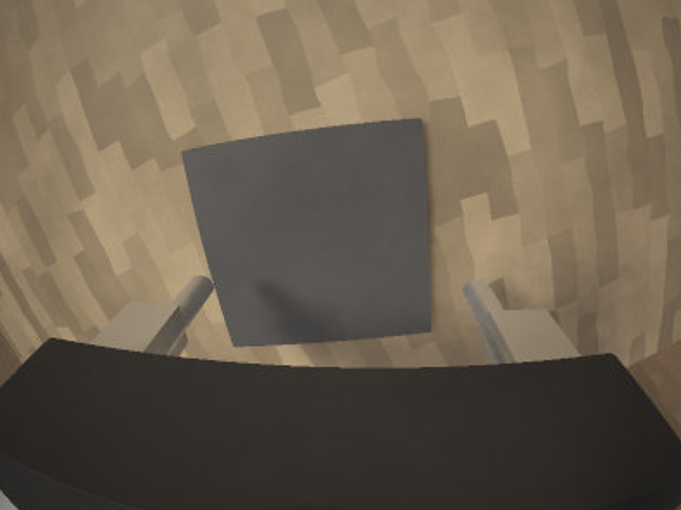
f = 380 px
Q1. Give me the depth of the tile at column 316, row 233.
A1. around 17.6 cm

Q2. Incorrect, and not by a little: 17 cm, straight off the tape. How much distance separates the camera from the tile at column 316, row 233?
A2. 17 cm

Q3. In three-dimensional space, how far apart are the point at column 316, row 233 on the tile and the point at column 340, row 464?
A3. around 12.9 cm

